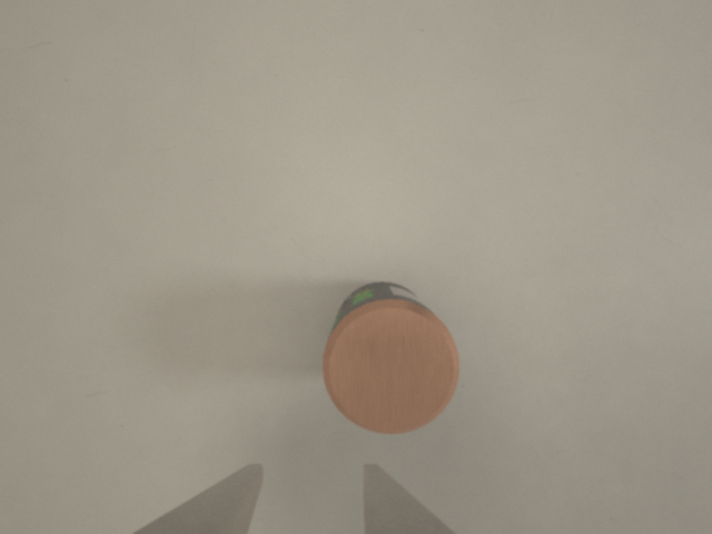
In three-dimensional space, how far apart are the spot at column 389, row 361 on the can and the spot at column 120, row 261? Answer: Approximately 23.9 cm.
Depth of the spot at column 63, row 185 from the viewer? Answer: Approximately 32.9 cm.
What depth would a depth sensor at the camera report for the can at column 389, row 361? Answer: Approximately 22.1 cm.
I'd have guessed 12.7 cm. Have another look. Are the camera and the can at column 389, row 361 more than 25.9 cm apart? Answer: Nope.
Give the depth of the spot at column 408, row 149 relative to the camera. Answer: Approximately 32.2 cm.
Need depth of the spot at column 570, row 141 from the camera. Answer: Approximately 32 cm.
